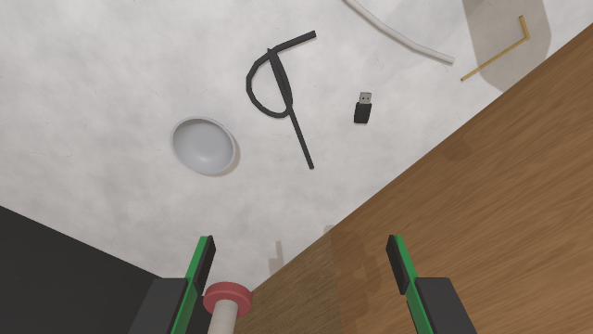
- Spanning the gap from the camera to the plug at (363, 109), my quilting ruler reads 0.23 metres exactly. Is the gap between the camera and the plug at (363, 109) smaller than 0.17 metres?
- no
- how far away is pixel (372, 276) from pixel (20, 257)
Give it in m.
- 0.56 metres
